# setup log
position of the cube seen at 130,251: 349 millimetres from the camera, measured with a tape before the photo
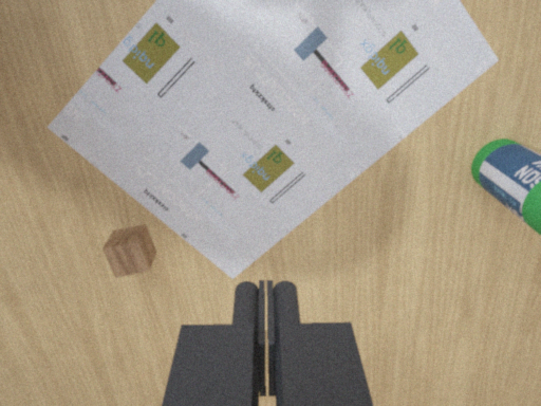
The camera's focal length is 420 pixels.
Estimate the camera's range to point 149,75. Around 318 millimetres.
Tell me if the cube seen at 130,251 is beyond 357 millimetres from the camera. No.
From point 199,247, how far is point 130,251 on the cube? Around 62 millimetres.
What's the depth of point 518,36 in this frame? Around 316 millimetres.
